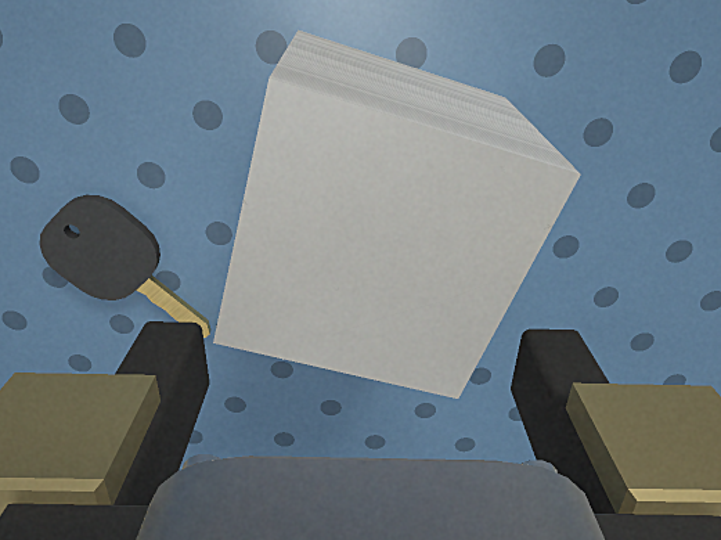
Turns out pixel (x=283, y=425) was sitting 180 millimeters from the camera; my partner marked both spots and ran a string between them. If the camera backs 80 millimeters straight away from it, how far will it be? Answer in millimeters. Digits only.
260
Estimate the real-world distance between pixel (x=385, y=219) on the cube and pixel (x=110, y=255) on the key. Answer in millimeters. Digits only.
89
